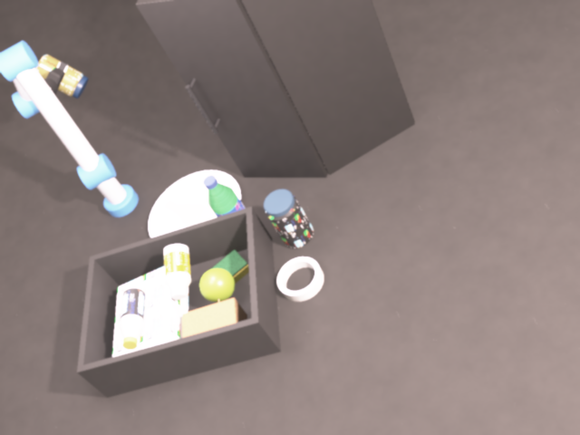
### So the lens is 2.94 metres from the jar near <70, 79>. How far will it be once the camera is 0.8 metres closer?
2.14 metres

